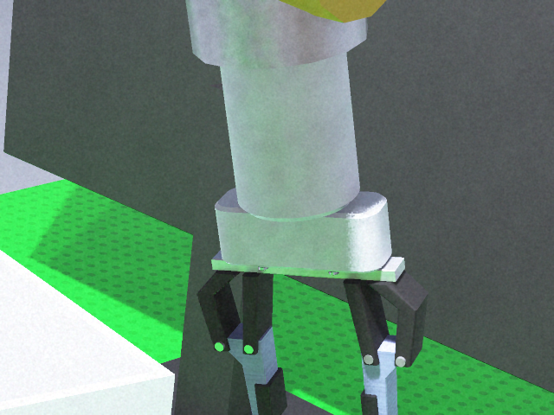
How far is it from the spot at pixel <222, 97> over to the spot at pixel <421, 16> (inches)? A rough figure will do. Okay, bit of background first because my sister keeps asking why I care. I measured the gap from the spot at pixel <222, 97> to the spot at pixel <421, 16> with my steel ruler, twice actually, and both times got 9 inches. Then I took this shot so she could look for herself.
9
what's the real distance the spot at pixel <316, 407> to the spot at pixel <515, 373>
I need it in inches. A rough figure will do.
14
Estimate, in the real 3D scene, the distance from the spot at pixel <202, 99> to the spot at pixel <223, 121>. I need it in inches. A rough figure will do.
3
